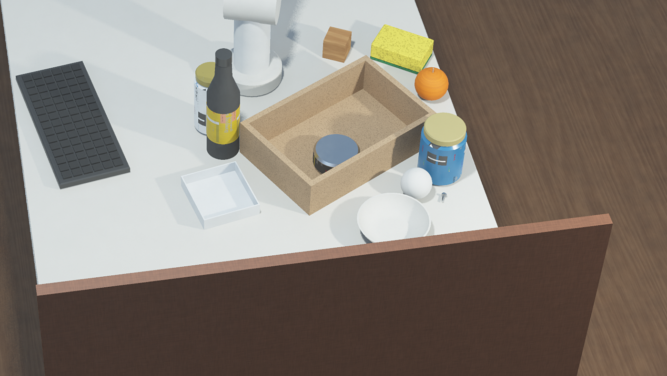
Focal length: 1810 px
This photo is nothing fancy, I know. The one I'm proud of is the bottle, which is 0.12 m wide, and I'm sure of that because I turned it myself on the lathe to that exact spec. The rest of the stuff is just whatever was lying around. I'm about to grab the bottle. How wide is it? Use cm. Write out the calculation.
Real span = 12.0 cm (given)
So the width is 12.0 cm.
